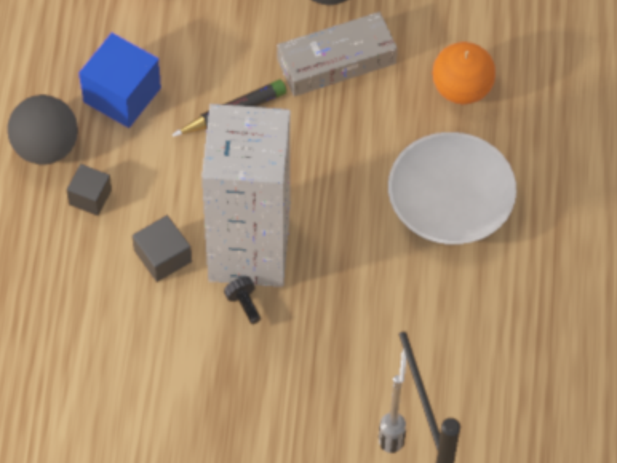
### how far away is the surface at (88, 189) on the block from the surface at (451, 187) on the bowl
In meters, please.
0.34

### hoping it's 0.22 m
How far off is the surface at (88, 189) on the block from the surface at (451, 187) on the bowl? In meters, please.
0.34

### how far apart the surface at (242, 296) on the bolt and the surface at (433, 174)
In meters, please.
0.23

